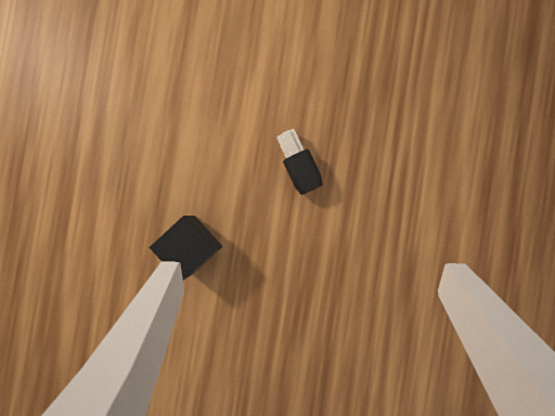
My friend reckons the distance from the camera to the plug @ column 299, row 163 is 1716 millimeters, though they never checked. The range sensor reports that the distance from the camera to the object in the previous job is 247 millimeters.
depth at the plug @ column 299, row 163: 217 millimeters
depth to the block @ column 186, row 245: 205 millimeters
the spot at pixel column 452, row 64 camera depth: 231 millimeters
